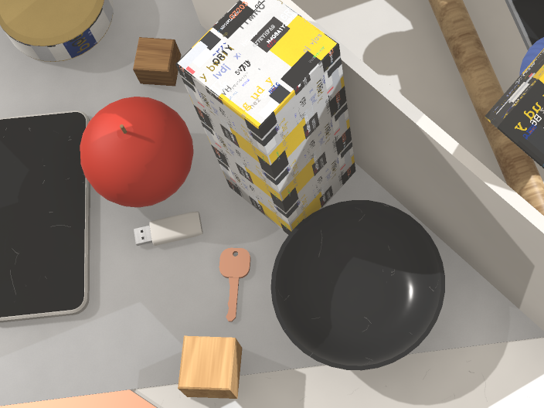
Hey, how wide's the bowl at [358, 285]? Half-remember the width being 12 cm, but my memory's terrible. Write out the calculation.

Distance ~ 75.4 cm
Opposite edges: (271, 285), (444, 285)
Span in pixels = 444 - 271 = 173 px
Focal length ~ 1110 px
Actual span = distance * span in pixels / focal length = 75.4 * 173 / 1110 = 11.8 cm
